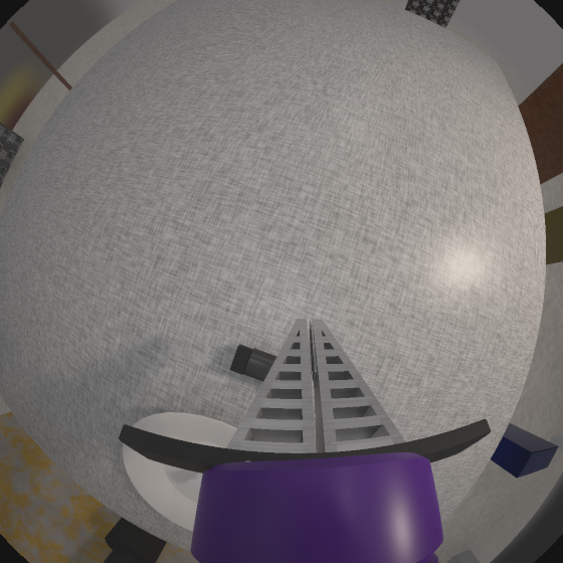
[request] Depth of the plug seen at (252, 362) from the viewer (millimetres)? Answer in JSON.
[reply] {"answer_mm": 155}
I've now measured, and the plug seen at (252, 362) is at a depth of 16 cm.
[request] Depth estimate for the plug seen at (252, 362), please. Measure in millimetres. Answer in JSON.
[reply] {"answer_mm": 160}
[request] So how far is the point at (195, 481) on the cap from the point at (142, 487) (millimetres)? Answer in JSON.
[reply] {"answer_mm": 77}
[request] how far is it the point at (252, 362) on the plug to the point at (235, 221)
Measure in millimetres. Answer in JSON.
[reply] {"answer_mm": 111}
